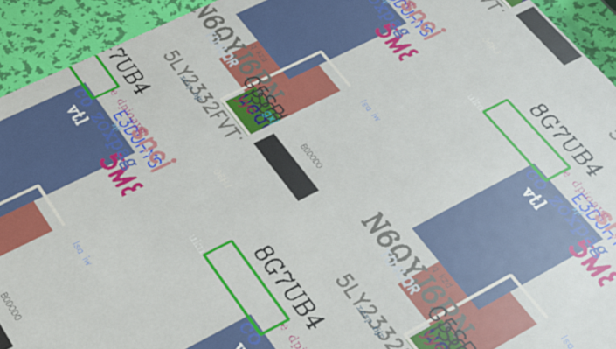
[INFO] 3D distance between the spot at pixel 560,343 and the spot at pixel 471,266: 2.8 centimetres
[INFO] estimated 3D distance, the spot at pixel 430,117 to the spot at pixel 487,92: 1.8 centimetres
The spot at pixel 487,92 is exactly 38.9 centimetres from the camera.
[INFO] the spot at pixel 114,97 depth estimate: 38.6 centimetres
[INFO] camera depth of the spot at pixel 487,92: 38.9 centimetres
